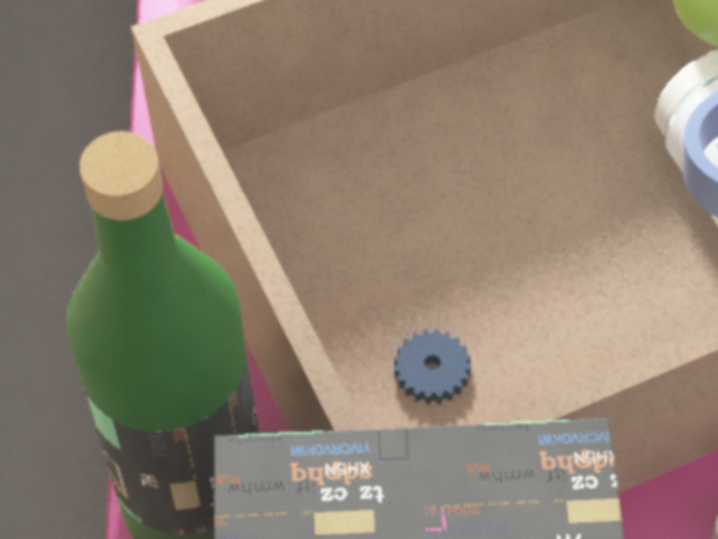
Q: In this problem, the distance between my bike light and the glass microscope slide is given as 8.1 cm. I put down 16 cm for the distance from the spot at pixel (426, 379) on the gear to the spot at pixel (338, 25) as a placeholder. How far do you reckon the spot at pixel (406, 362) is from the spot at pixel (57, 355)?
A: About 112 cm.
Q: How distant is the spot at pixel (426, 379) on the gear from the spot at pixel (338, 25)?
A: About 20.4 cm.
